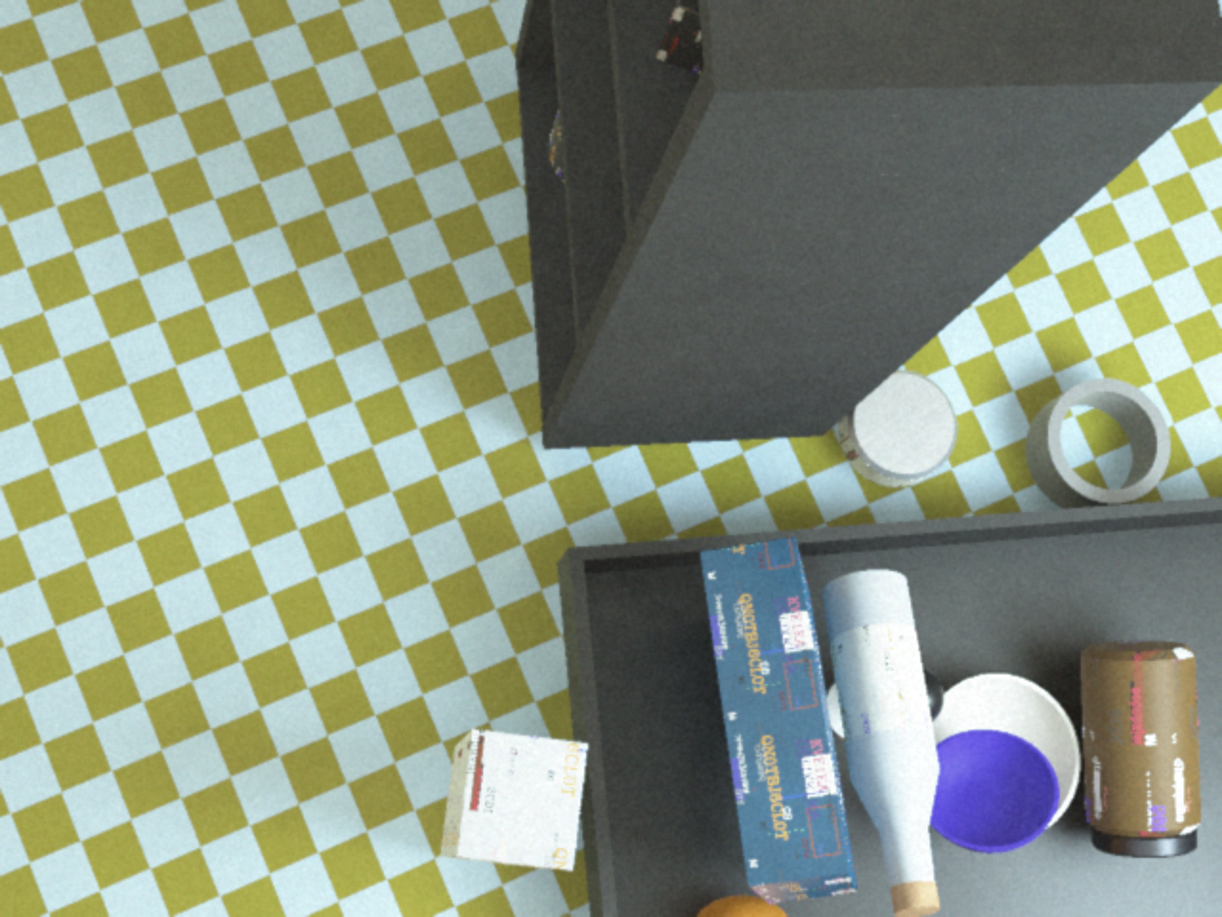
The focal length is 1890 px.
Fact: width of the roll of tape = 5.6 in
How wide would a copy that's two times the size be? 11.2 in.
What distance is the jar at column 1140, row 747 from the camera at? ~70.7 in.
